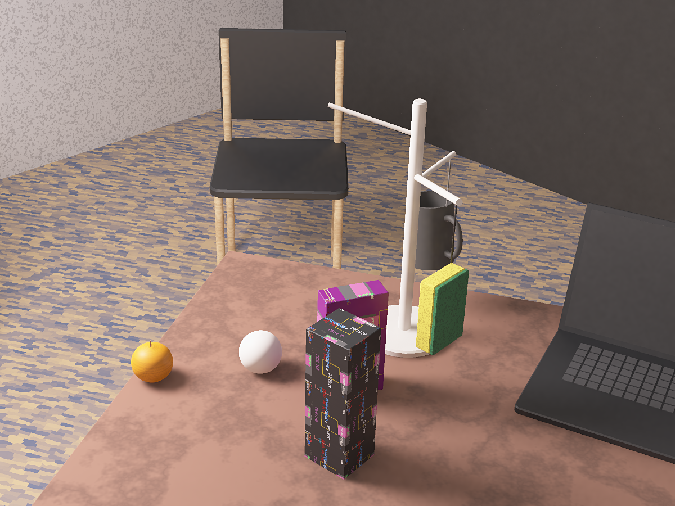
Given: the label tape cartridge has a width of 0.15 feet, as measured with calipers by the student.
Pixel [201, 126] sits 15.5 feet from the camera.
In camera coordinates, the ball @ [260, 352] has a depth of 5 feet.
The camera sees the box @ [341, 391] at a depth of 4.2 feet.
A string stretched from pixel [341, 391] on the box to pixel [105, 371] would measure 6.3 feet.
